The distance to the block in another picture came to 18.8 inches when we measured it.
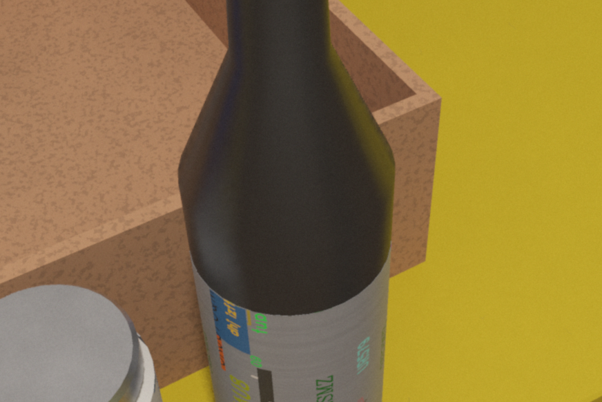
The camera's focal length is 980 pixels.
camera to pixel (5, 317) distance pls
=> 14.2 inches
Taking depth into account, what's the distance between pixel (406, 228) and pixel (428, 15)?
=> 9.6 inches
